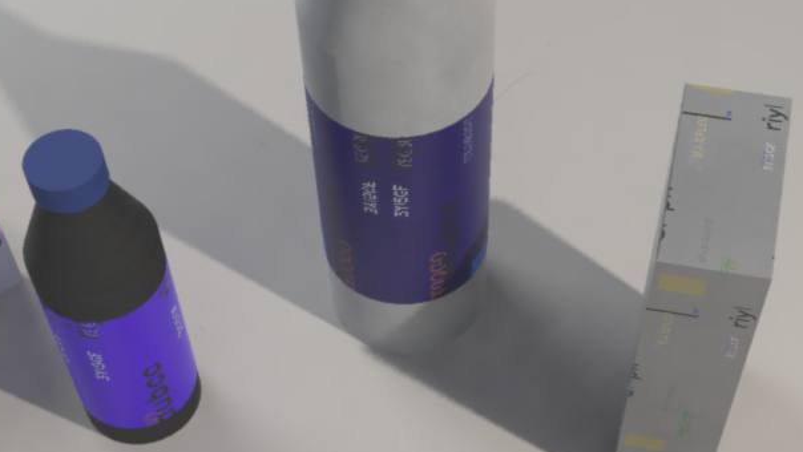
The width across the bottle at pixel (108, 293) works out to 52 mm.
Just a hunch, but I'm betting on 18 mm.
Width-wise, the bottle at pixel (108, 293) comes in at 52 mm.
